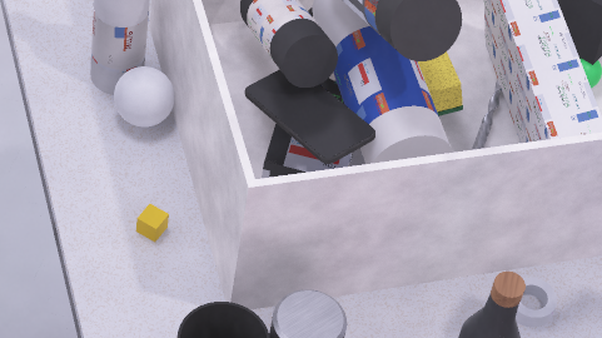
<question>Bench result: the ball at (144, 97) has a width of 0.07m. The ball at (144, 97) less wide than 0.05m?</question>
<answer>no</answer>
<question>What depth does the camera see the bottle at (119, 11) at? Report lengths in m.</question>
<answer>2.24</answer>
